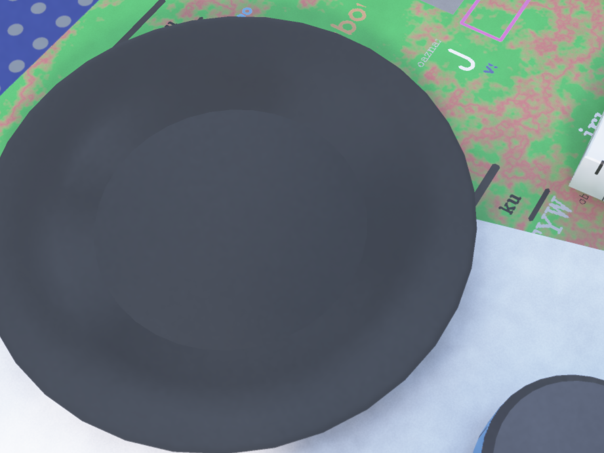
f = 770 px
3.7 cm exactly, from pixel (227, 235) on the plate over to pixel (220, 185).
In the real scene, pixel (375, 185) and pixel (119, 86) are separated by 18.7 cm, point to point.
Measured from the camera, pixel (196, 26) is 53.3 cm away.
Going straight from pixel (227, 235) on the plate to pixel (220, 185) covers 3.7 cm.
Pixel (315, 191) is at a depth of 49.4 cm.
